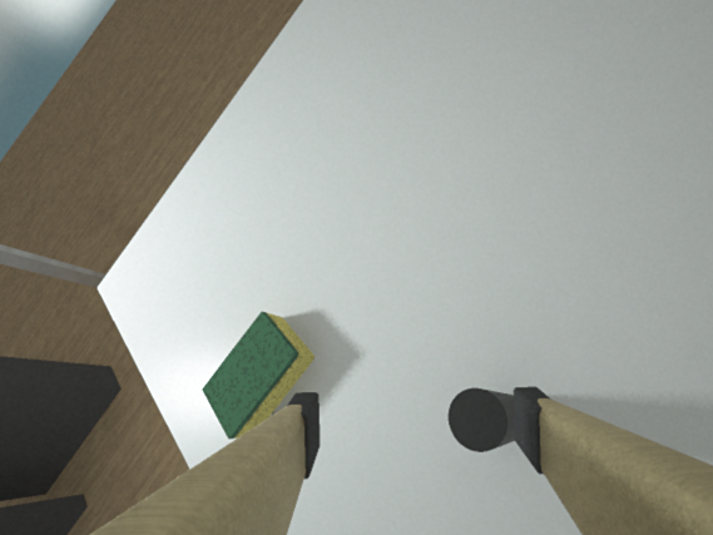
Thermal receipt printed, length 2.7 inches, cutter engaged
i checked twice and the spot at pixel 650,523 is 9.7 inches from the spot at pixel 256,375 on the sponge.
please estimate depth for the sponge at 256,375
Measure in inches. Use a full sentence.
In camera coordinates, the sponge at 256,375 has a depth of 10.6 inches.

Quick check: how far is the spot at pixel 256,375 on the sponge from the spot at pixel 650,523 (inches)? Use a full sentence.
In the real scene, the spot at pixel 256,375 on the sponge and the spot at pixel 650,523 are separated by 9.7 inches, point to point.

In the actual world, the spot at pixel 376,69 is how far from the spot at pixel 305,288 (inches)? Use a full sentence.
The segment joining the spot at pixel 376,69 and the spot at pixel 305,288 has a length of 8 inches.

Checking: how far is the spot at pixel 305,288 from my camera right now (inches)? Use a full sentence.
The distance from the camera to the spot at pixel 305,288 is 11.9 inches.

